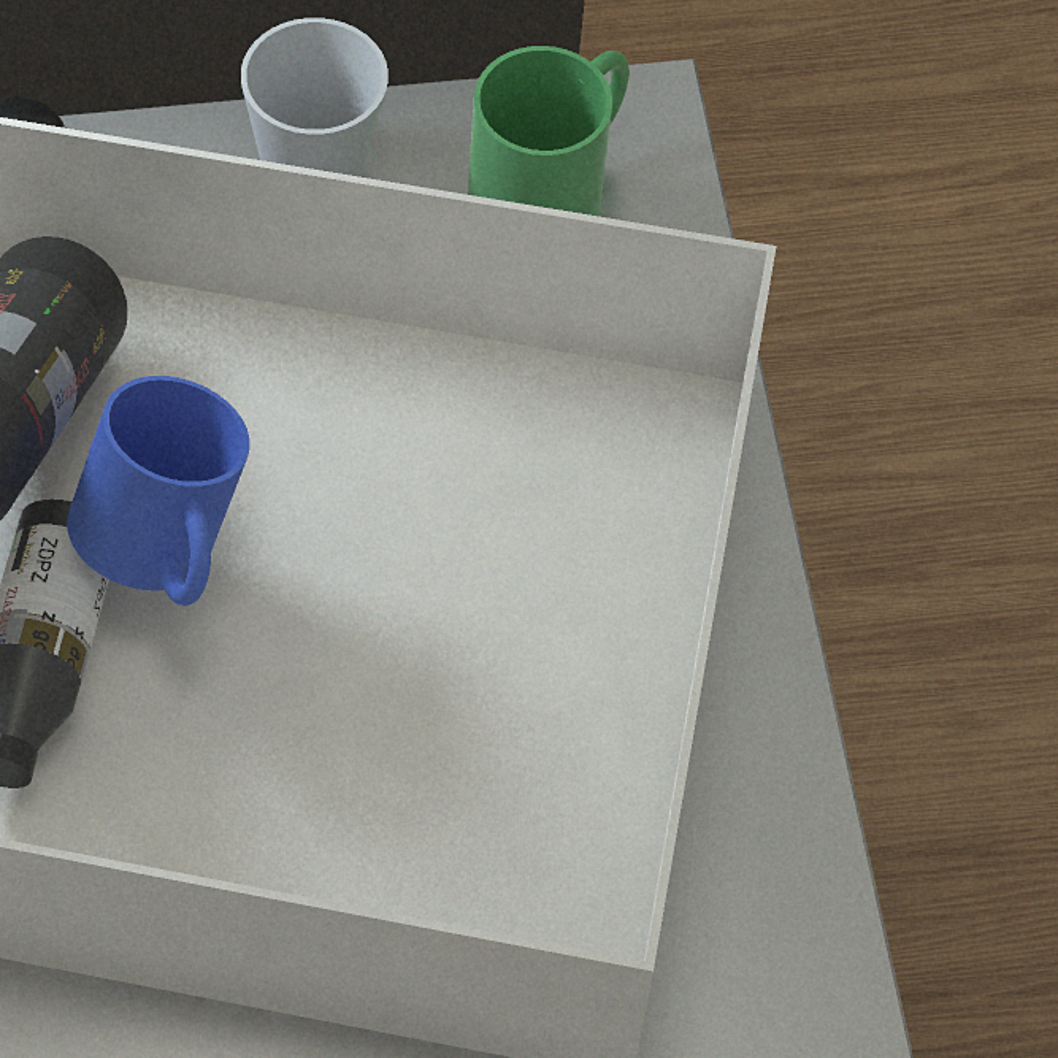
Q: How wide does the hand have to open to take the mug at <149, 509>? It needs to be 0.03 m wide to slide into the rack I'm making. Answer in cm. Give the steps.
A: Distance ≈ 180.5 cm
Opposite edges: (87, 460), (227, 507)
Size in the image = √((227 − 87)² + (507 − 460)²) = 148 px
Focal length ≈ 3770 px
Physical size = distance × size in the image ÷ focal length = 180.5 × 148 ÷ 3770 = 7.1 cm
